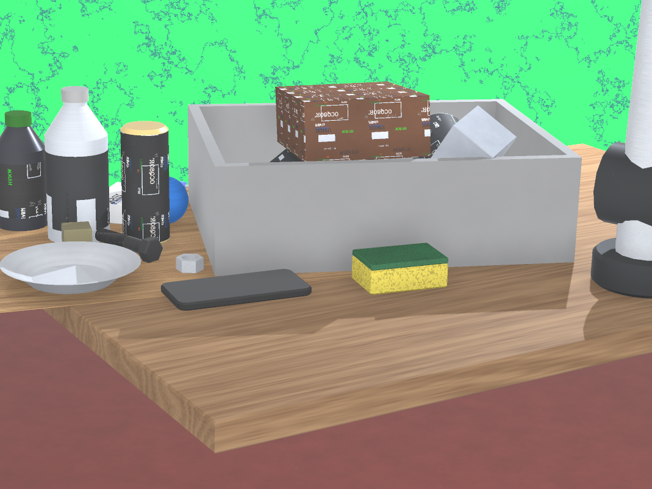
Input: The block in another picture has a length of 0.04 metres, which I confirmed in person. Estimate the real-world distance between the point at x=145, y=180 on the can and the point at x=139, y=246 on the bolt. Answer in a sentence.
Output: The segment joining the point at x=145, y=180 on the can and the point at x=139, y=246 on the bolt has a length of 0.08 metres.
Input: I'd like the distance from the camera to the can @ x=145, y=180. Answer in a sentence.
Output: The camera is separated from the can @ x=145, y=180 by 1.69 metres.
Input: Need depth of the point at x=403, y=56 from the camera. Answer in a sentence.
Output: The point at x=403, y=56 has a depth from the camera of 3.99 metres.
